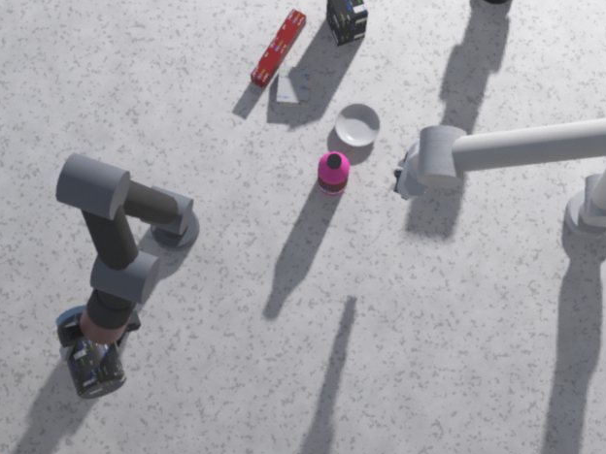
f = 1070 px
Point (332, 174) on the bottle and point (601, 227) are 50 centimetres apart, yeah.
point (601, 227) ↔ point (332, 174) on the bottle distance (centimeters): 50
